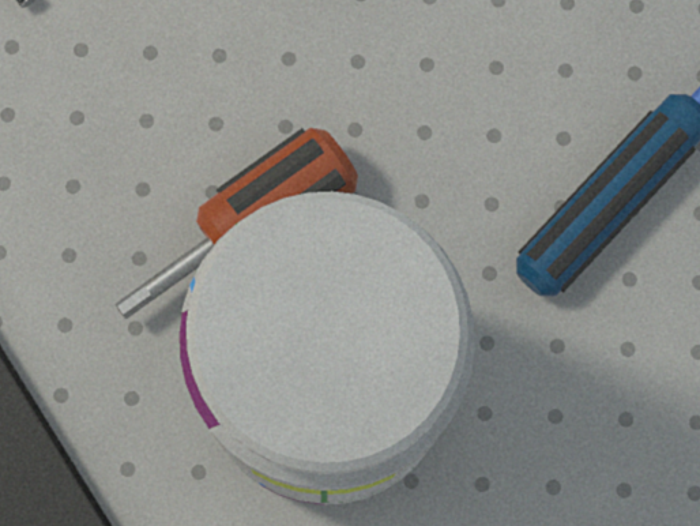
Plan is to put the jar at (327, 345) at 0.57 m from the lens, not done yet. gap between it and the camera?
Approximately 0.516 m
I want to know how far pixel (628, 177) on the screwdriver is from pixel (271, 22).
Approximately 0.115 m
